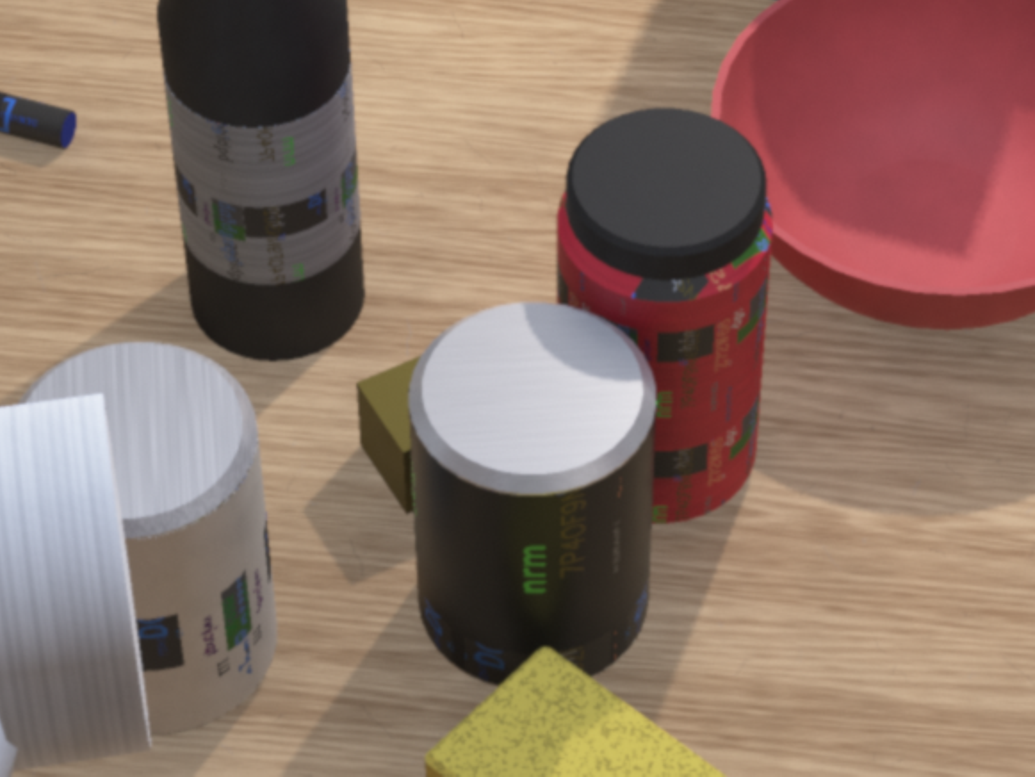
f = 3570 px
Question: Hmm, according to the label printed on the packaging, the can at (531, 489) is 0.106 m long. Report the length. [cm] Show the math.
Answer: Physical size: about 10.6 cm (from the question)
There's nothing to calculate: the length is 10.6 cm.
